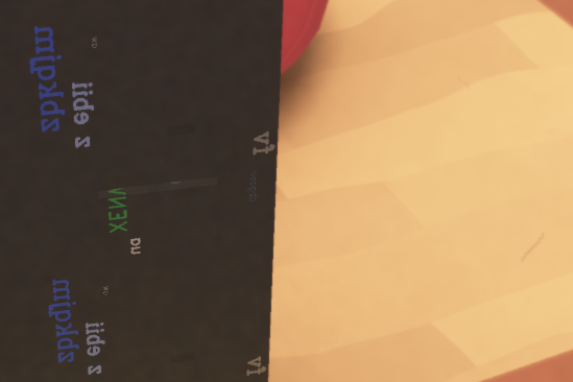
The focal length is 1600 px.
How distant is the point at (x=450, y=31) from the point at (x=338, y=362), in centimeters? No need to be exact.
Somewhere around 17 centimetres.
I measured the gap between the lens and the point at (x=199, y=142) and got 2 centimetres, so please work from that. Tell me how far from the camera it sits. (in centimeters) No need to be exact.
It looks closer to 28 centimetres, so I'd double-check that 2 centimetres.
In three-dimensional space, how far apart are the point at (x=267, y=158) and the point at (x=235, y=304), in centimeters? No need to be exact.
Around 3 centimetres.
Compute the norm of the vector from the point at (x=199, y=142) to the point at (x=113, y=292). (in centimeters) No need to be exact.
roughly 4 centimetres
